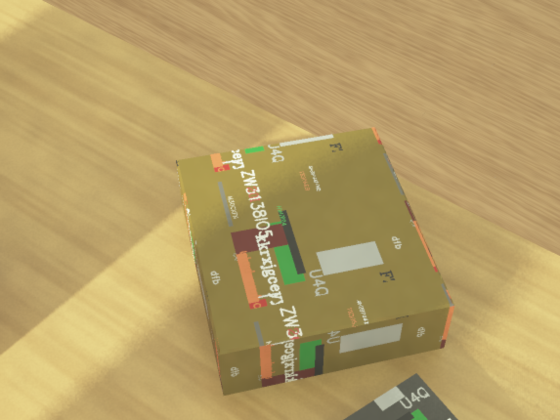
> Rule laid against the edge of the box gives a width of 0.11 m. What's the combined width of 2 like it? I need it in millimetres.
220 mm.
